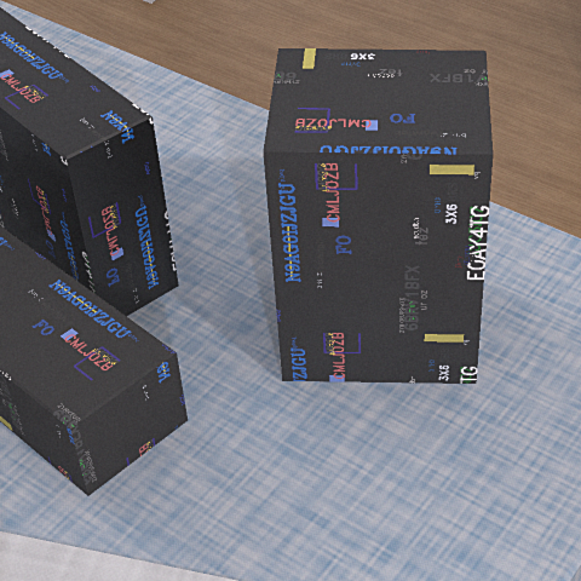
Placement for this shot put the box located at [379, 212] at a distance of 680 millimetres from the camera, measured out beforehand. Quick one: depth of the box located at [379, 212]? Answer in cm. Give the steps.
Depth ≈ 68.0 cm, as given
No estimate is needed, so the answer is 68.0 cm.
